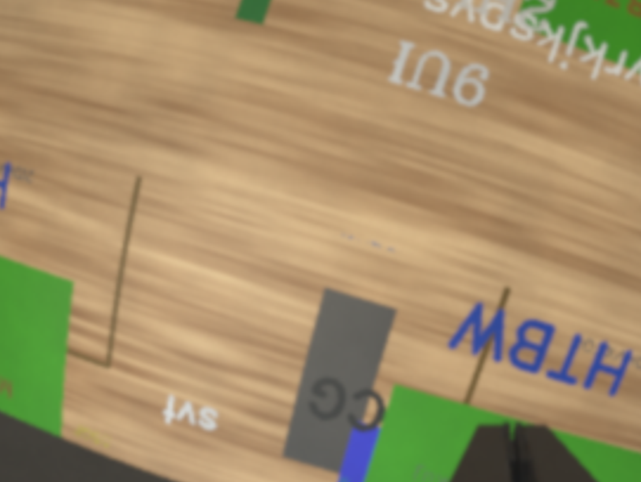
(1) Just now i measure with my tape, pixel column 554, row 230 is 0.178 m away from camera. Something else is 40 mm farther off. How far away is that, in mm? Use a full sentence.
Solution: That would be 218 mm.
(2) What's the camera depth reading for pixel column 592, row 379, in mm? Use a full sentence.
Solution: The z-distance from the camera to pixel column 592, row 379 is 182 mm.
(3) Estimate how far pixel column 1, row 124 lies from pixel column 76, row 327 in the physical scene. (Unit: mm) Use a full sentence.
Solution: The distance from pixel column 76, row 327 to pixel column 1, row 124 is 80 mm.
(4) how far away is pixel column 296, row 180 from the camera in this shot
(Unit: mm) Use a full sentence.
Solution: The depth of pixel column 296, row 180 is 190 mm.
